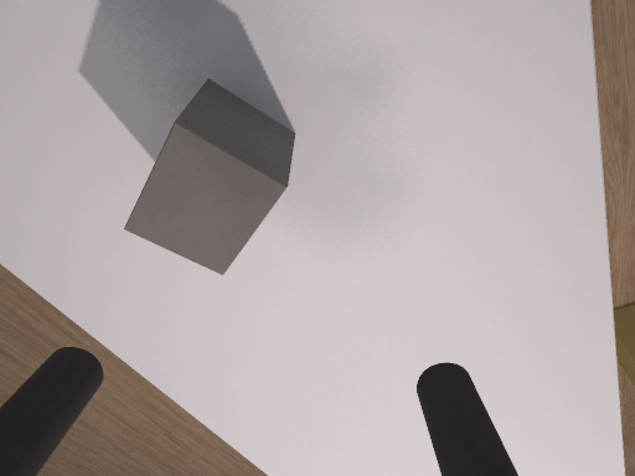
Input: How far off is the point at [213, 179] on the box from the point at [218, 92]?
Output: 83mm
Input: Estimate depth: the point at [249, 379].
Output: 564mm
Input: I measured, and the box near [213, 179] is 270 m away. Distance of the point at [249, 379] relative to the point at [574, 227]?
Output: 437mm
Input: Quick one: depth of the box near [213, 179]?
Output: I think there's been a mix-up: it looks like 269mm, not 270 m.
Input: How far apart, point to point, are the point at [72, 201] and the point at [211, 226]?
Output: 187mm
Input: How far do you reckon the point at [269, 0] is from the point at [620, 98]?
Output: 1329mm
